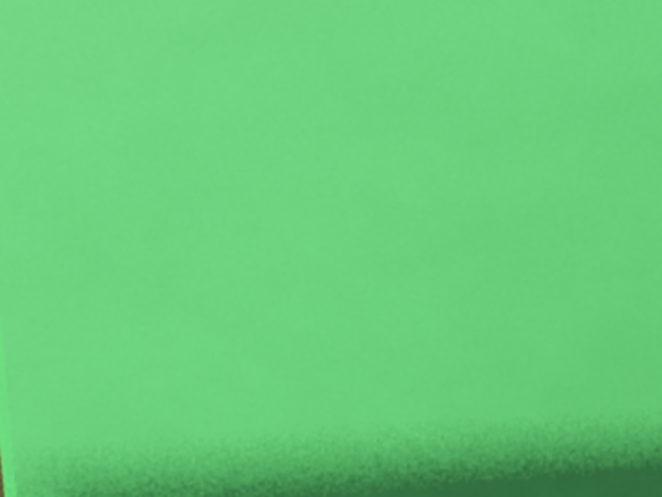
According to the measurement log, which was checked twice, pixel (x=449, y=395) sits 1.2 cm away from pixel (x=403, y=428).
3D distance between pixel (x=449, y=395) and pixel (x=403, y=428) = 1.2 cm
